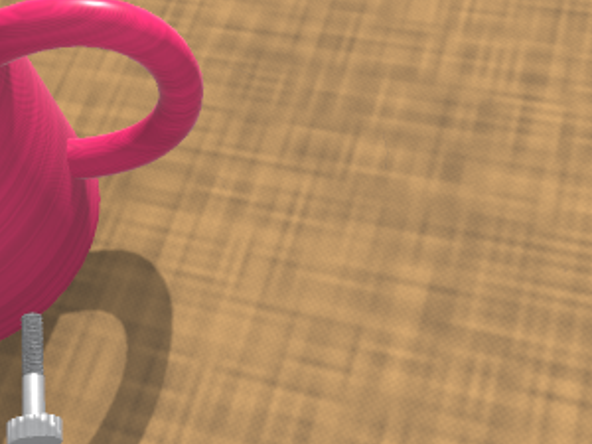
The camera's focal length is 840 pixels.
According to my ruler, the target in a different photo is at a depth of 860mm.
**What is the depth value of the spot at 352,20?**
238mm.

